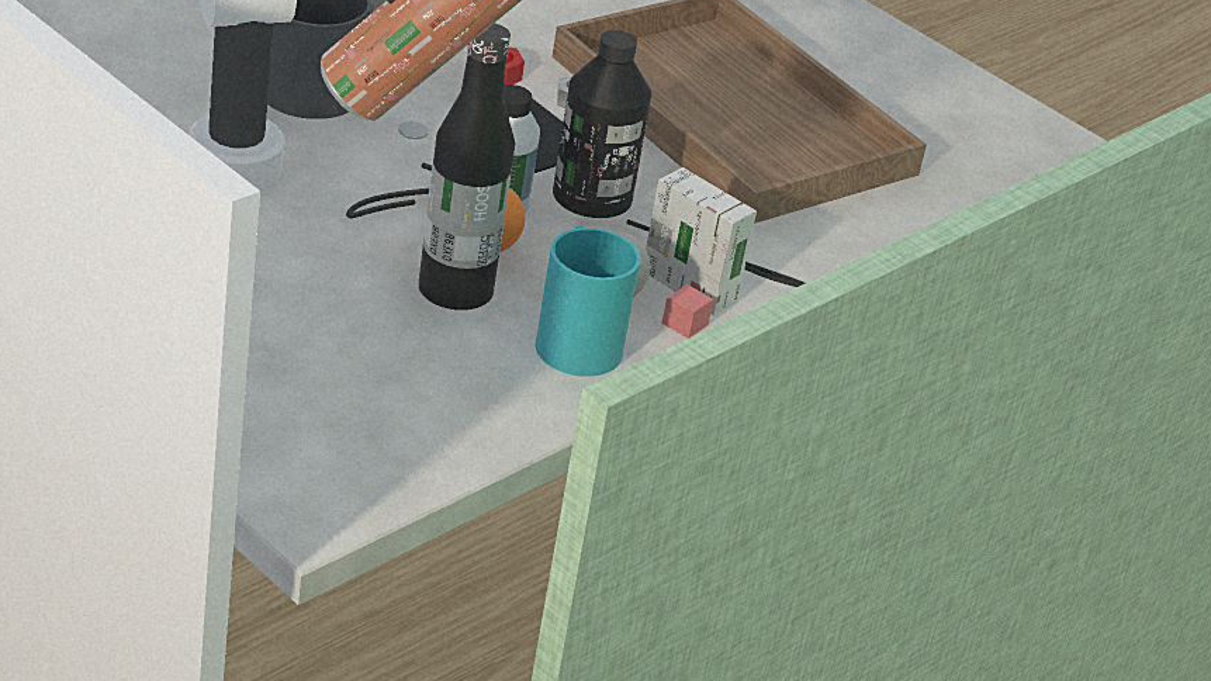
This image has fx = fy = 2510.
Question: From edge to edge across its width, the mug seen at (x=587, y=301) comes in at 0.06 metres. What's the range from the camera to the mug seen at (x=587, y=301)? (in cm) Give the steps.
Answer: Real size: about 6.0 cm (as stated)
Edges: (543, 294), (630, 310)
Size in the image = sqrt((630 - 543)^2 + (310 - 294)^2) = 88 px
Depth = focal length * real size / size in the image = 2510 * 6.0 / 88 = 171.1 cm
